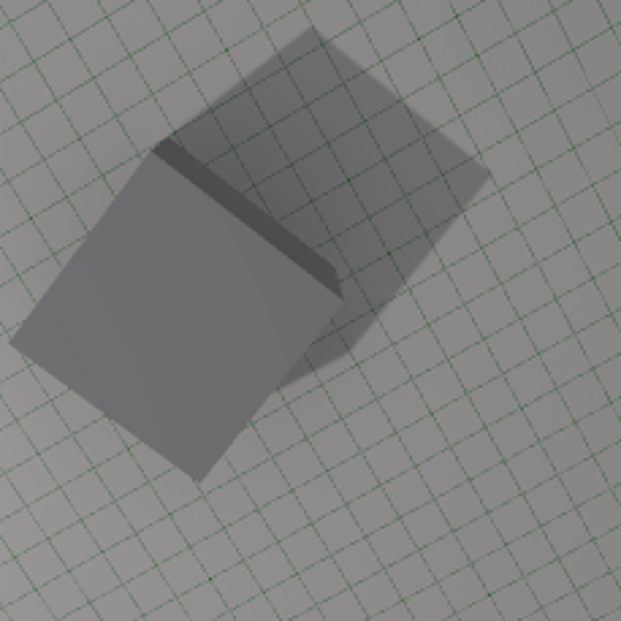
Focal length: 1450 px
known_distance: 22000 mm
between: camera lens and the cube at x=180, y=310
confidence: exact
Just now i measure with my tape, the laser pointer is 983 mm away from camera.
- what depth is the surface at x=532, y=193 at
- 359 mm.
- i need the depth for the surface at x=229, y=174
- 357 mm.
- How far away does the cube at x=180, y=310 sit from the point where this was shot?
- About 310 mm, going by the photo. Is 22000 mm a typo?
